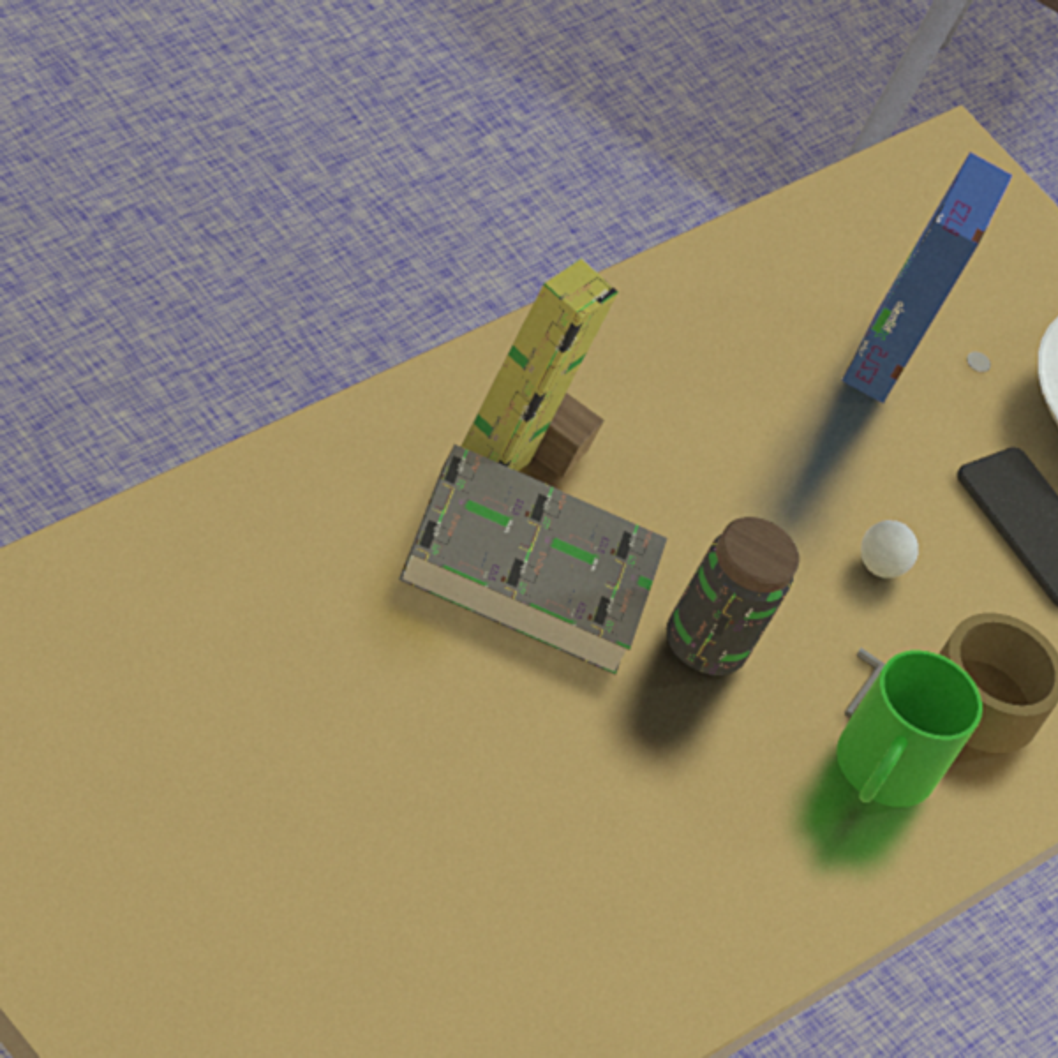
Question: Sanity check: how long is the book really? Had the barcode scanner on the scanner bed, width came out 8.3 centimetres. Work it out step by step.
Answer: Depth ≈ 363.3 cm
Endpoints: (425, 511), (643, 606)
Span in pixels = √((643 − 425)² + (606 − 511)²) = 238 px
Focal length ≈ 5070 px
True span = depth × span in pixels / focal length = 363.3 × 238 / 5070 = 17.1 cm
